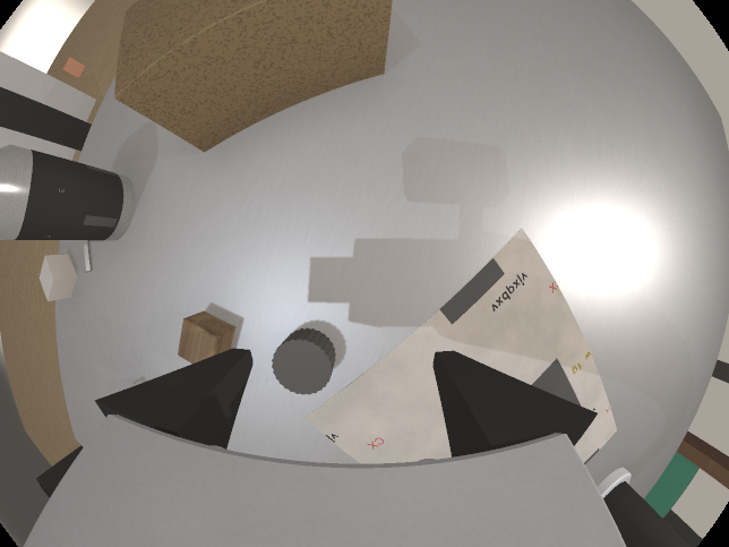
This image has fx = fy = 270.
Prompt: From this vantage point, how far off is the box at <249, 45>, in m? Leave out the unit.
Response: 0.091

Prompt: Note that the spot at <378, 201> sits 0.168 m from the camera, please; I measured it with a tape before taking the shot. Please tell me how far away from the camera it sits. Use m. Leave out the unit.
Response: 0.168

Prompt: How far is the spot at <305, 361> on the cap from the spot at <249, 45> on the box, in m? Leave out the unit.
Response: 0.175

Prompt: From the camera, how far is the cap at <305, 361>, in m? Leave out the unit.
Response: 0.15

